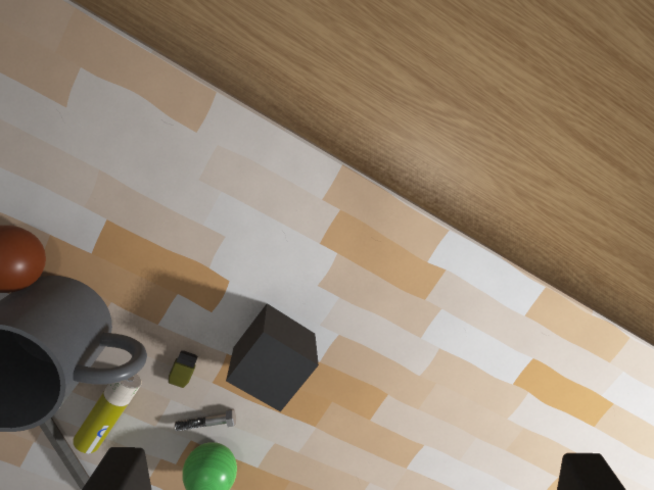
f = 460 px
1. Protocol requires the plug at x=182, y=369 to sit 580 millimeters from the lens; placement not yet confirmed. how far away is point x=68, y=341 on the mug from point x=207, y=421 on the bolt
133 millimeters.
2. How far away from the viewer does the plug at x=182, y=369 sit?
354 millimeters.
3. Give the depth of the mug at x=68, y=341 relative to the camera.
287 millimeters.
